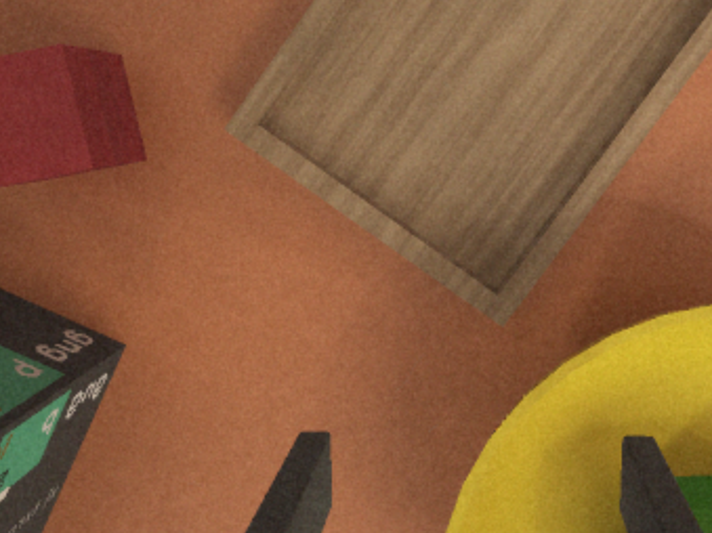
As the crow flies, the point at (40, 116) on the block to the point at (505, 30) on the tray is 13.1 cm.
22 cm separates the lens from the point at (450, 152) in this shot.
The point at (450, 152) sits 22 cm from the camera.
